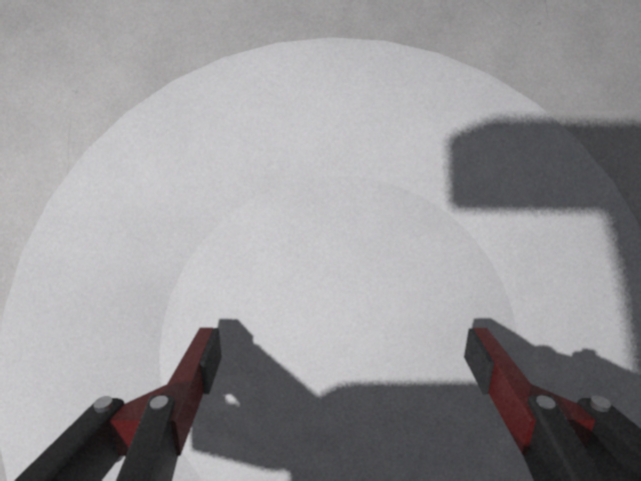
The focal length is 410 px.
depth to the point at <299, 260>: 16.5 cm
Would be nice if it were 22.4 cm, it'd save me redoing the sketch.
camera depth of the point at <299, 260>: 16.5 cm
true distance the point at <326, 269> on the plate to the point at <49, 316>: 10.3 cm
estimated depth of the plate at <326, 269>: 16.5 cm
